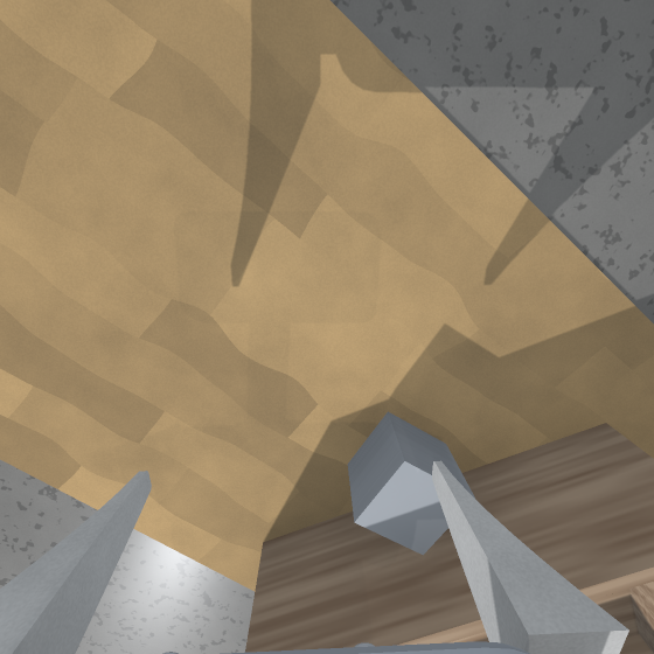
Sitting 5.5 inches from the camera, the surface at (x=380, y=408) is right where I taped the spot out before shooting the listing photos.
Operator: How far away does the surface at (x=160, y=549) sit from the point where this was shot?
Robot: about 6.4 inches
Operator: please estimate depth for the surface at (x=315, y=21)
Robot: about 3.9 inches
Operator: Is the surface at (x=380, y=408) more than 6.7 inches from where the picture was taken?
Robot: no
